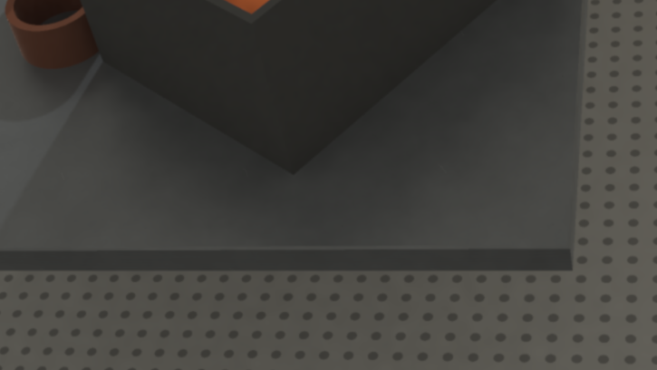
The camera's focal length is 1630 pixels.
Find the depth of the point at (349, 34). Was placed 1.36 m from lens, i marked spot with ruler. No need to estimate: it's 1.36 m.
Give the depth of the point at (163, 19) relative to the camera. 1.38 m from the camera.
